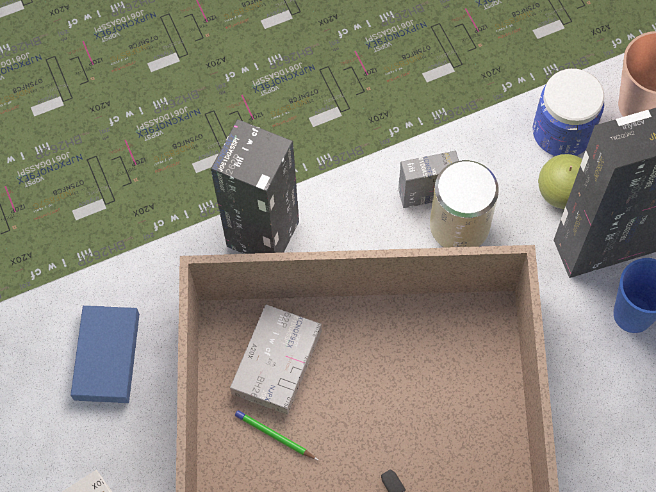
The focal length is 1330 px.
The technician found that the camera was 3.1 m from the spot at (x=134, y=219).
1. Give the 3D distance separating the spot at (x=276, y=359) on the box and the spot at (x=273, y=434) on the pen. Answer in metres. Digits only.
0.11
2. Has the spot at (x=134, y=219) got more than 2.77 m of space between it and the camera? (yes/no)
yes
